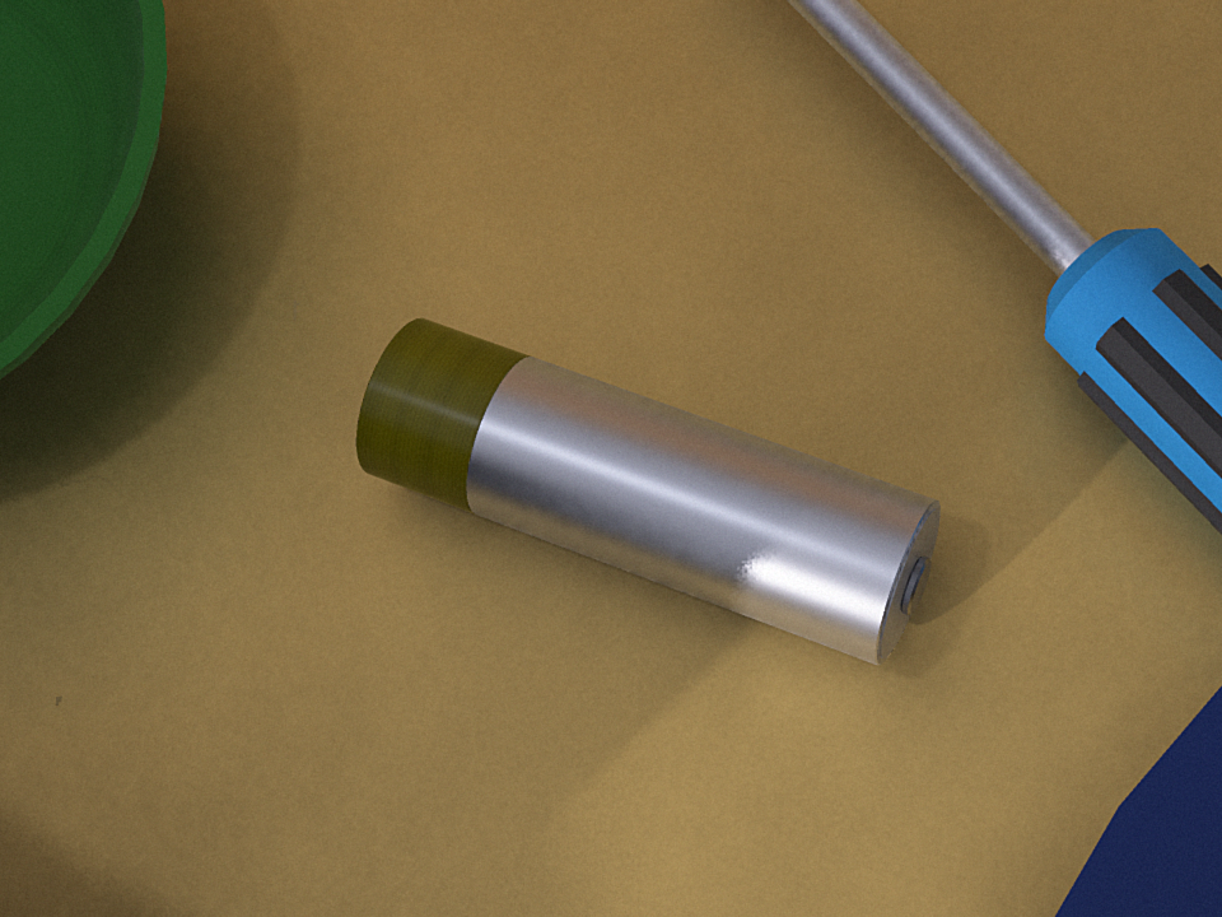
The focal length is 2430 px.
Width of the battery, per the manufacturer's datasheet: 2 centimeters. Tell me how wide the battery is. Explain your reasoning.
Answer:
Actual size = 2.0 cm (as stated)
So the width is 2.0 cm.
